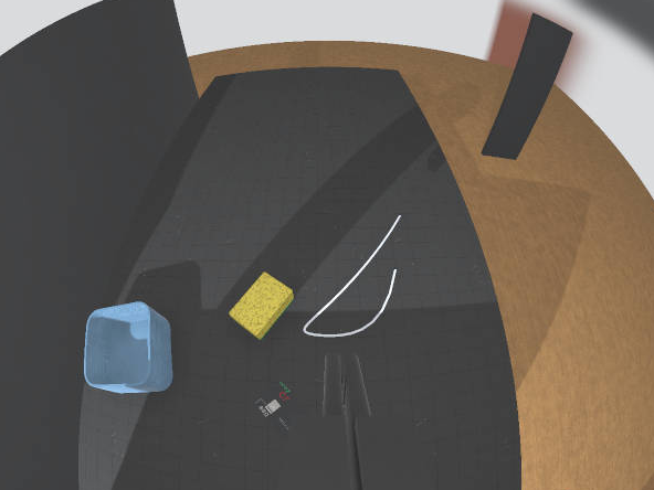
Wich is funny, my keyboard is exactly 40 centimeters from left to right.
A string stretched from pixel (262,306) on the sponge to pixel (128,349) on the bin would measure 27 centimeters.
